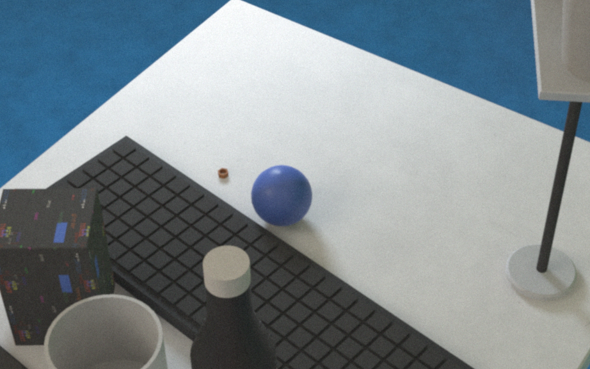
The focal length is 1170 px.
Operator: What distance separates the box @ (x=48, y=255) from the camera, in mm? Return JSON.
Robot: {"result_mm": 918}
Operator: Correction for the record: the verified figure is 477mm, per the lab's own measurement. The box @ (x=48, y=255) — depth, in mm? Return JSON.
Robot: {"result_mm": 477}
